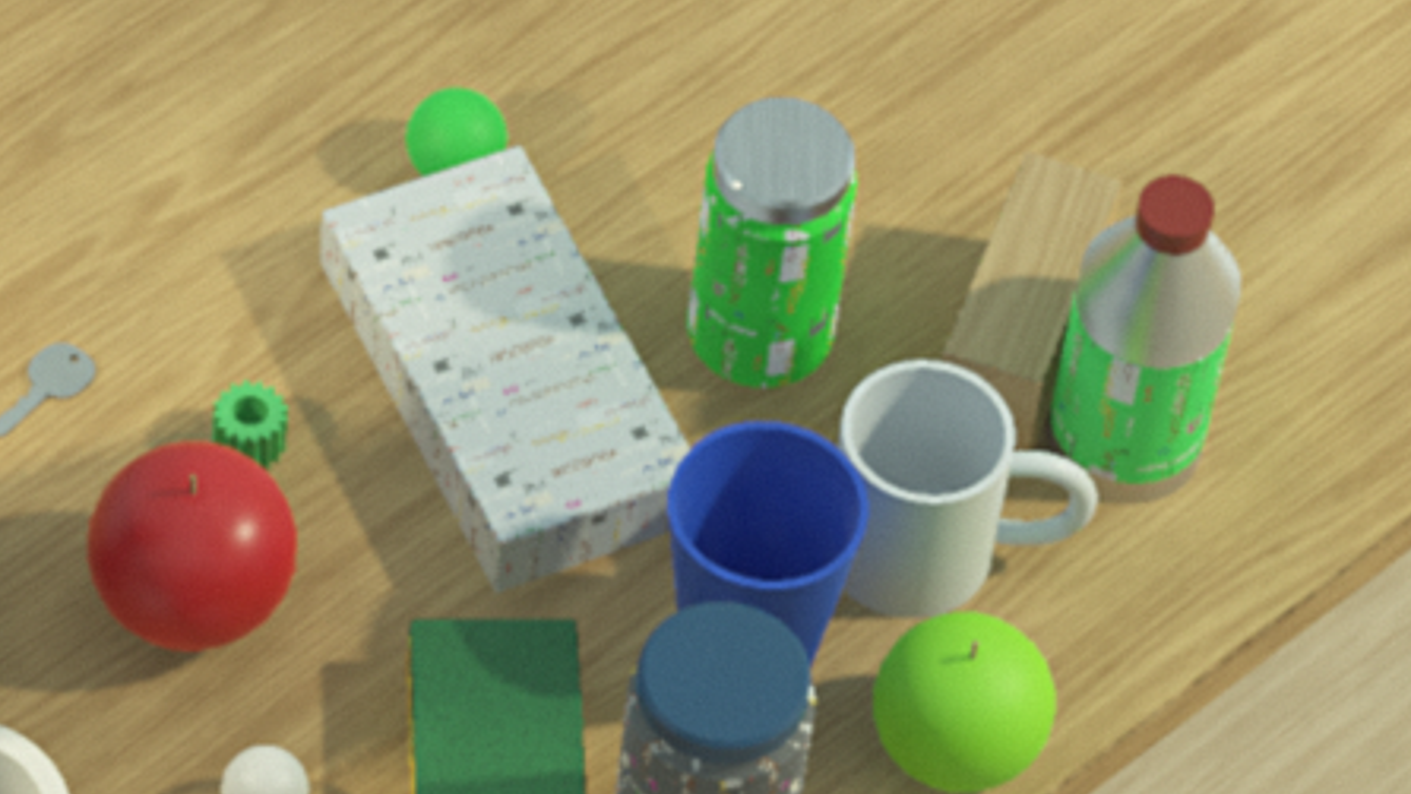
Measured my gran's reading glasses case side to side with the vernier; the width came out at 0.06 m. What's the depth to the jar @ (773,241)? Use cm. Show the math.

Real span: about 6.0 cm
Opposite edges: (700, 232), (847, 253)
Span in pixels = sqrt((847 - 700)^2 + (253 - 232)^2) = 148 px
Focal length: about 6520 px
Depth = focal length * real span / span in pixels = 6520 * 6.0 / 148 = 264.3 cm
